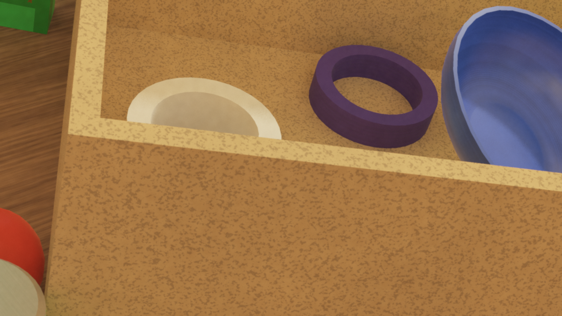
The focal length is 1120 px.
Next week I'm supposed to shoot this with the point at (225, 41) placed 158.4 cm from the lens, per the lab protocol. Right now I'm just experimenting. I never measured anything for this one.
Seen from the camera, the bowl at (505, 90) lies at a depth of 74.4 cm.
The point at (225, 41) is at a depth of 93.6 cm.
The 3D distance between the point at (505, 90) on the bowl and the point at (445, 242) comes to 22.3 cm.
